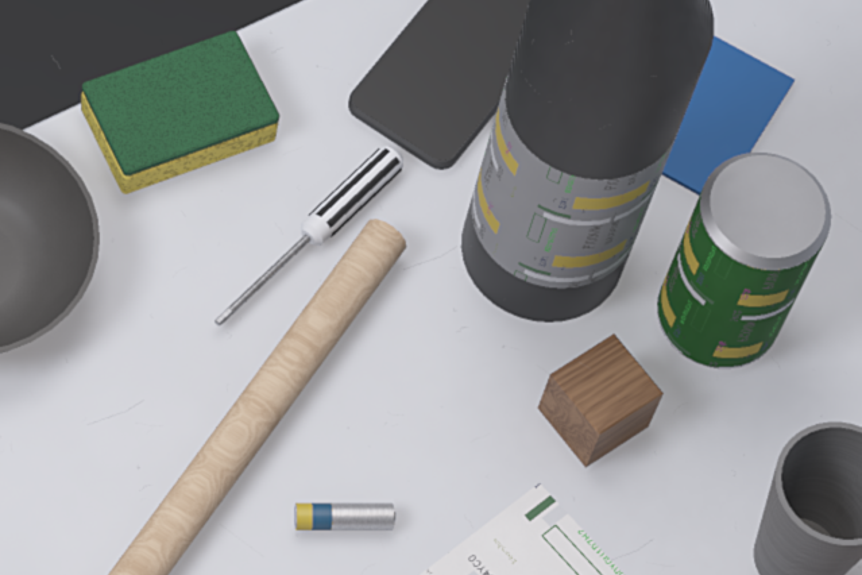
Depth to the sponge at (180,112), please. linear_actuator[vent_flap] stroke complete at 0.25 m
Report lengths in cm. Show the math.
True span ≈ 9.4 cm
Endpoints: (97, 141), (262, 82)
Apparent span = √((262 - 97)² + (141 - 82)²) = 175 px
Focal length ≈ 3400 px
Distance from the camera = focal length · true span / apparent span = 3400 · 9.4 / 175 = 182.6 cm
